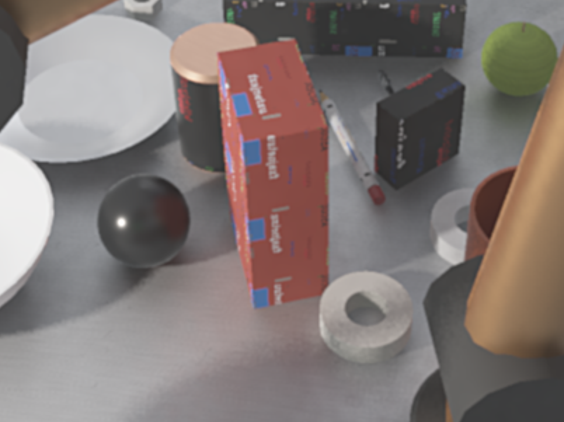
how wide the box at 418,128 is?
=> 0.084 metres
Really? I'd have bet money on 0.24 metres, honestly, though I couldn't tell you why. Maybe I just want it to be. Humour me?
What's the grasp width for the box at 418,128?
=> 0.084 metres
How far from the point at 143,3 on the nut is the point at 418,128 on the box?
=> 0.337 metres
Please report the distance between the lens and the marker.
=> 0.986 metres
